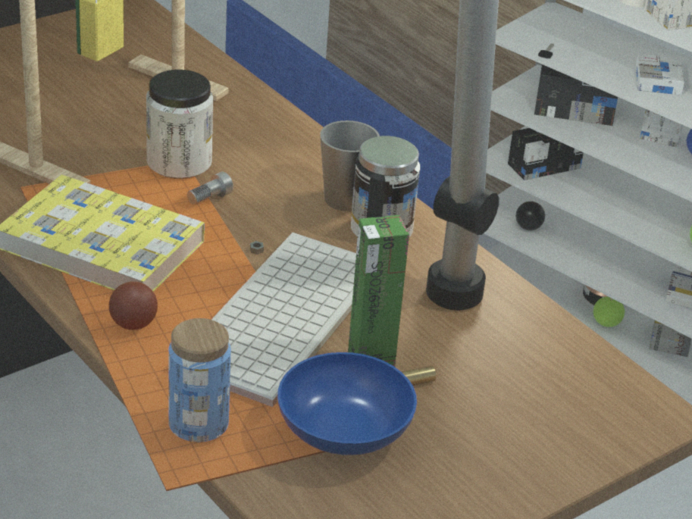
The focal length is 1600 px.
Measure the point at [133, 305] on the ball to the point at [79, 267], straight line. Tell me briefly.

Around 0.14 m.

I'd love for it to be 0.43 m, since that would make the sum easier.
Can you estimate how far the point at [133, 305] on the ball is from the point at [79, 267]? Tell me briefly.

0.14 m

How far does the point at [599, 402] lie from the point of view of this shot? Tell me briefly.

Looks like 1.83 m.

